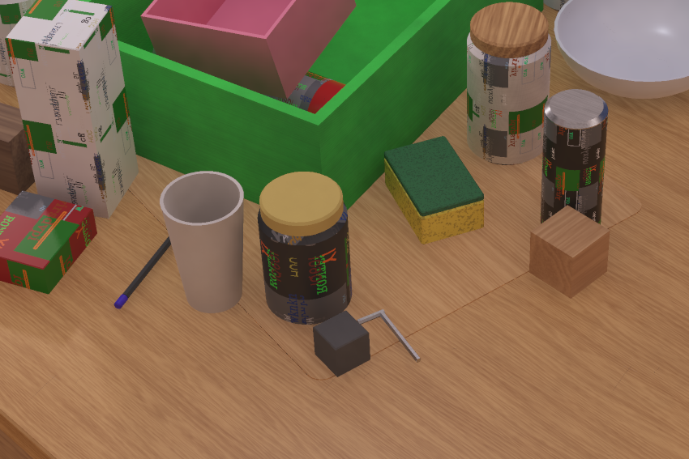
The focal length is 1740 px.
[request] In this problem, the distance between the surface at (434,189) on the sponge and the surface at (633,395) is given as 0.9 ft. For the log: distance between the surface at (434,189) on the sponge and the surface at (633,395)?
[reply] 0.9 ft
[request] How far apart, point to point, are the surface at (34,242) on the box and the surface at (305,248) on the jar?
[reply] 0.9 ft
